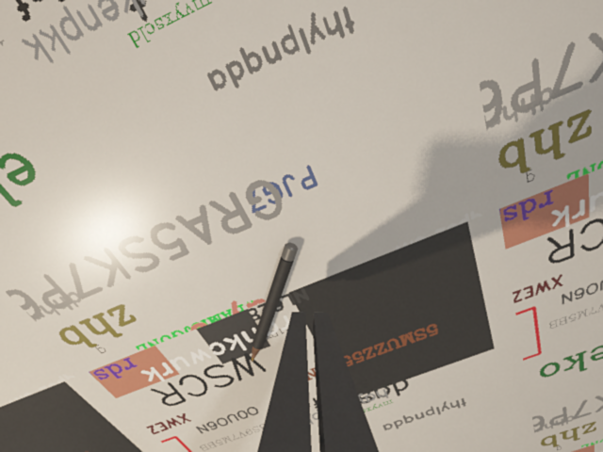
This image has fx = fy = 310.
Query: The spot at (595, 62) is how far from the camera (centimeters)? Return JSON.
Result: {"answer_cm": 14.7}
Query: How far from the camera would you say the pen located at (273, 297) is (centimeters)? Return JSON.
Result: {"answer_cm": 18}
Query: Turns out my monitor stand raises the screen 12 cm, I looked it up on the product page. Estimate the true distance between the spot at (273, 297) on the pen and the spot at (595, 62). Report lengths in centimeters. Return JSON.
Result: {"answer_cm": 19.7}
